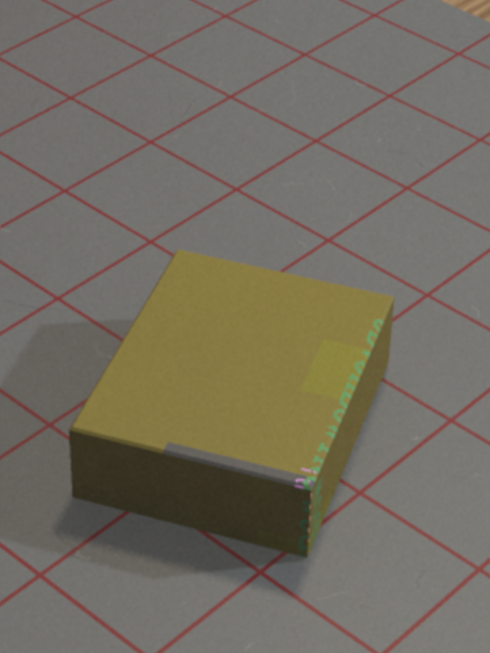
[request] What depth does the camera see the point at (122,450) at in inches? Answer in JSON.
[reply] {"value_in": 20}
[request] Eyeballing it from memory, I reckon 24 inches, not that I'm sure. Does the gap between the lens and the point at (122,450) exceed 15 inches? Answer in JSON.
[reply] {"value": true}
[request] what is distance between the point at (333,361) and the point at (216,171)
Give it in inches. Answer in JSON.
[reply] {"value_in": 6}
